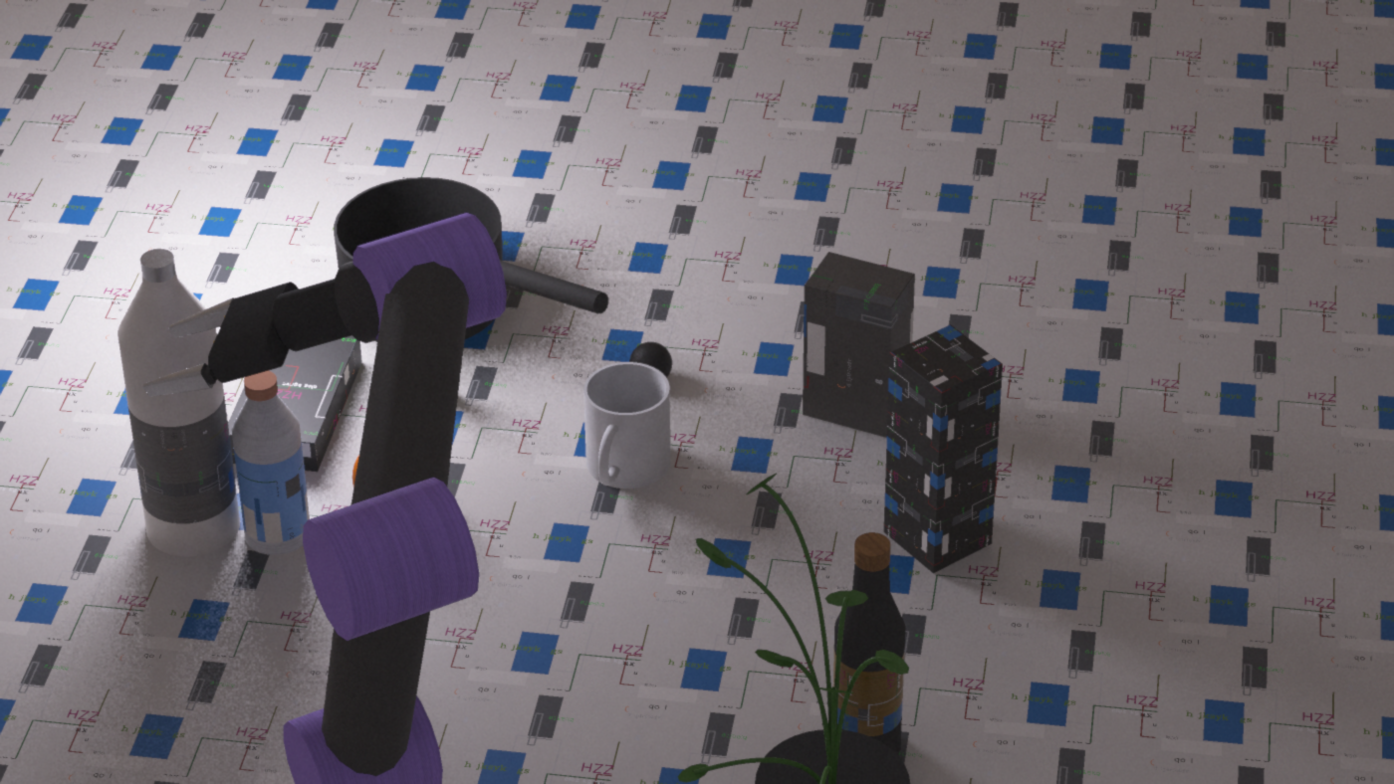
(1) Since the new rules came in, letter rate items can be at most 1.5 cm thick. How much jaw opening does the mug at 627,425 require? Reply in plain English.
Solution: Just about 8 cm.
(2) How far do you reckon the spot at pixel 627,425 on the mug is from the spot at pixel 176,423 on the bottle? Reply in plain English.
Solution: approx 42 cm
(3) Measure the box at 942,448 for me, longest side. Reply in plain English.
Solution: It measures roughly 23 cm.
